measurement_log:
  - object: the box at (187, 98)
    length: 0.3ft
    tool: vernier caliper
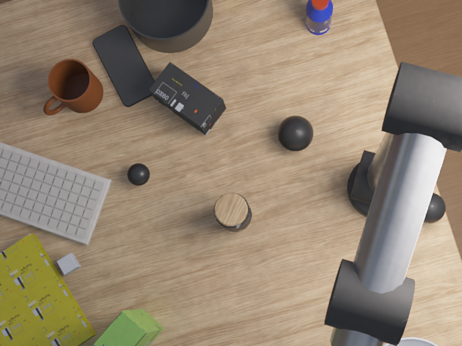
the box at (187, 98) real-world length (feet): 0.3
